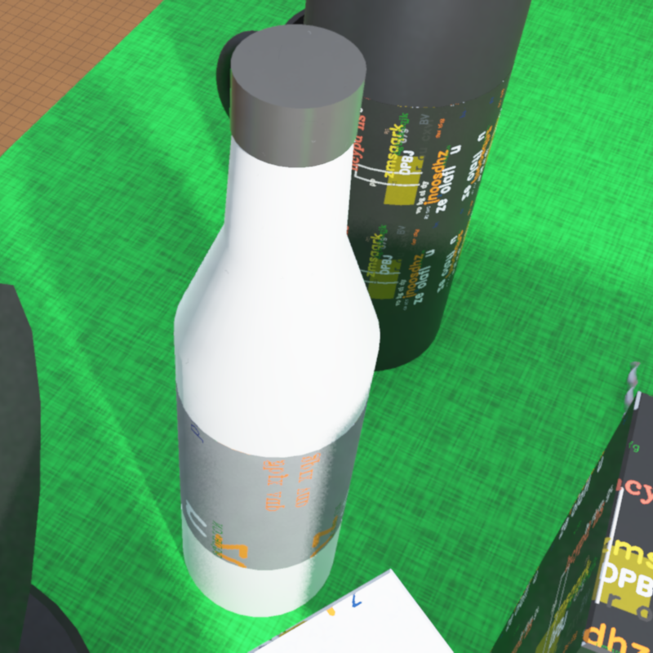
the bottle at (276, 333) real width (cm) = 5.7
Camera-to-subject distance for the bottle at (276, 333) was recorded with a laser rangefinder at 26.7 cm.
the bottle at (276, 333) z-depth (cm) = 26.7
